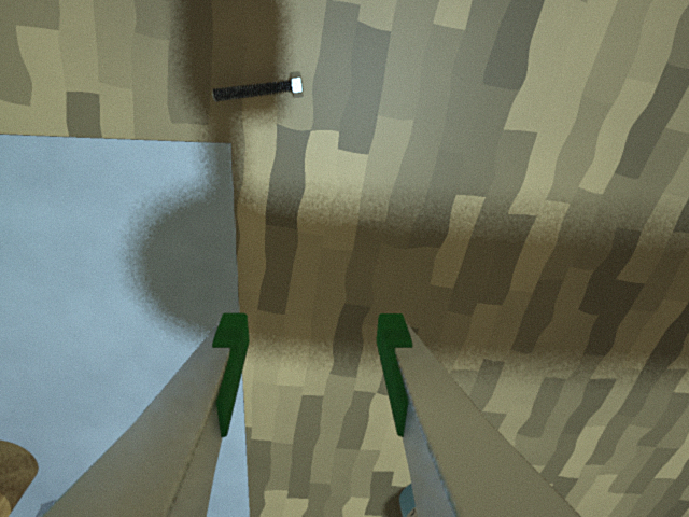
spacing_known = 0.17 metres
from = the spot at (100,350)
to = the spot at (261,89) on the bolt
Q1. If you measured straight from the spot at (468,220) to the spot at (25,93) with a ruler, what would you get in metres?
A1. 0.21

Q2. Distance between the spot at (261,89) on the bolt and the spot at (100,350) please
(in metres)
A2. 0.17

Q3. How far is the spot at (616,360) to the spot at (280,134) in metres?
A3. 0.24

